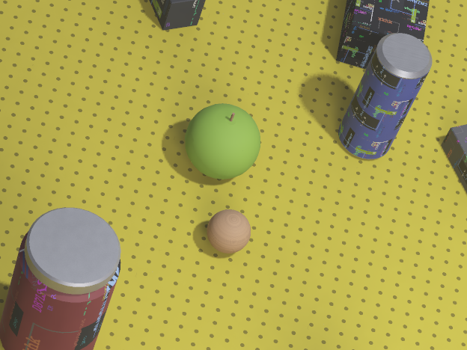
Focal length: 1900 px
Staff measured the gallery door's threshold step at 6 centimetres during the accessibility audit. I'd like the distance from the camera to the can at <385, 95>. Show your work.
Actual size ≈ 5.2 cm
Edge pixels: (359, 84), (410, 109)
Size in pixels = √((410 − 359)² + (109 − 84)²) = 57 px
Distance = focal length × actual size / size in pixels = 1900 × 5.2 / 57 = 173.3 cm
